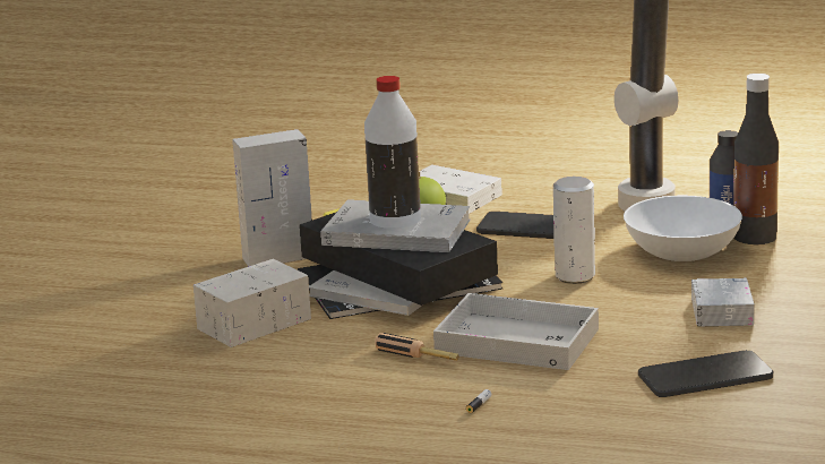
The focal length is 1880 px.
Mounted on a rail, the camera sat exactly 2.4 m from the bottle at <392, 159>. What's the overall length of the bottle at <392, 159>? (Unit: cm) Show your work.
Distance from the camera ≈ 240.0 cm (from the question)
Opposite edges: (387, 76), (395, 227)
Apparent size = √((395 - 387)² + (227 - 76)²) = 151 px
Real size = distance from the camera · apparent size / focal length = 240.0 · 151 / 1880 = 19.3 cm
